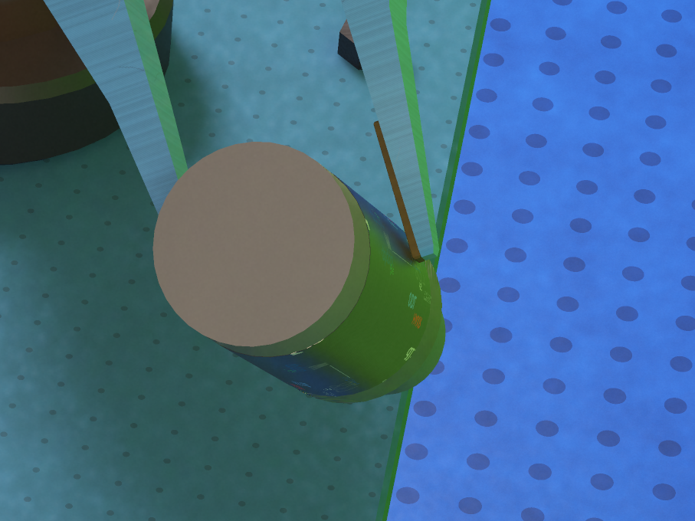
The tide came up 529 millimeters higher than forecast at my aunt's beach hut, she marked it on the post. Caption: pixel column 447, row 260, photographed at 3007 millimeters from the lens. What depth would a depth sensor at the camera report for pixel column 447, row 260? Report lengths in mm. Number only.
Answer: 3007
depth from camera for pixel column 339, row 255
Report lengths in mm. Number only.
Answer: 1147
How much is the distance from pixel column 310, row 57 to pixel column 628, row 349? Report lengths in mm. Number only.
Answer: 1110
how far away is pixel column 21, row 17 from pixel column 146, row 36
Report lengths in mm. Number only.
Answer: 538
